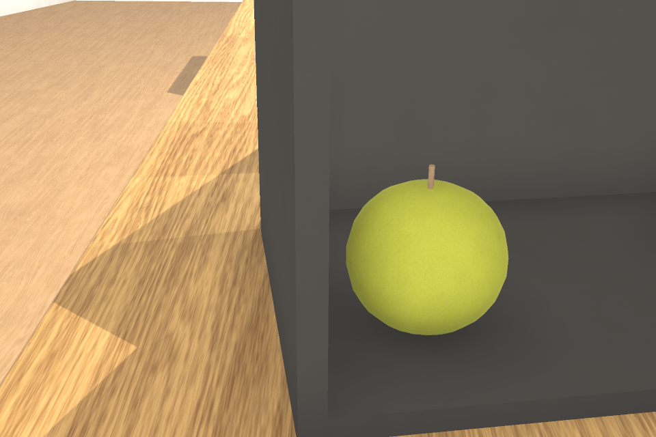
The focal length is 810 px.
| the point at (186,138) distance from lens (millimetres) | 631 |
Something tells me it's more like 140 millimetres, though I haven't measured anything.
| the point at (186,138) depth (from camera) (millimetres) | 631 |
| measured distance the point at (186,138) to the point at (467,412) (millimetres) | 384 |
